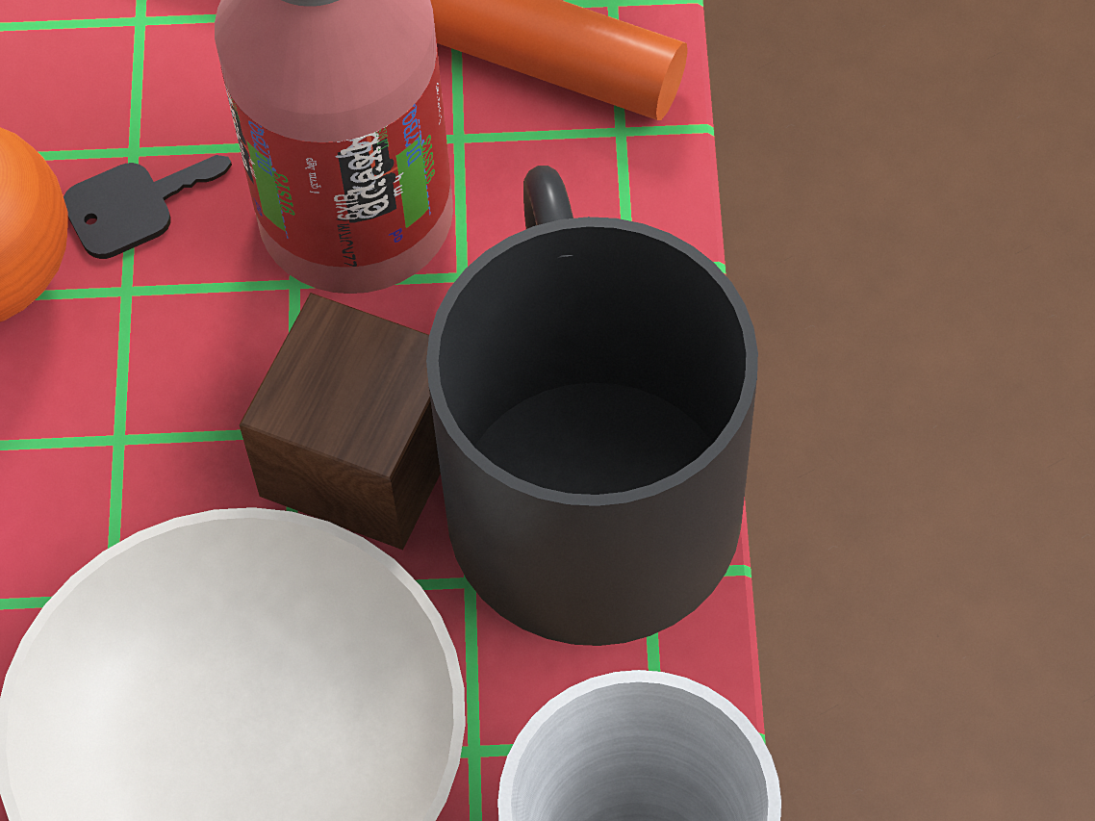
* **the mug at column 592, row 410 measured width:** 8 cm
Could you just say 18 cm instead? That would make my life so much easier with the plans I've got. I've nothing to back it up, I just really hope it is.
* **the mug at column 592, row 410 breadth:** 8 cm
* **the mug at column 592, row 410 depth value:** 70 cm
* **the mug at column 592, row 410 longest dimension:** 12 cm
